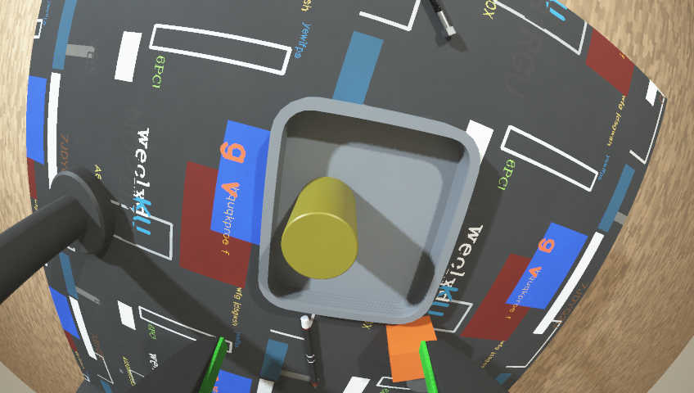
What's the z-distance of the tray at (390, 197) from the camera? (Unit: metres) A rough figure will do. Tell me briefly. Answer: Around 0.23 metres.
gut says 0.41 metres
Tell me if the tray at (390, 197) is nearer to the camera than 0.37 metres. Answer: Yes
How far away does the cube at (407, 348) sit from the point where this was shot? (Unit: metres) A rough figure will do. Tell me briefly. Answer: Roughly 0.24 metres from the viewpoint.
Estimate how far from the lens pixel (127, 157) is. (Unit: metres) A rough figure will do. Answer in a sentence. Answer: Pixel (127, 157) sits about 0.22 metres away.
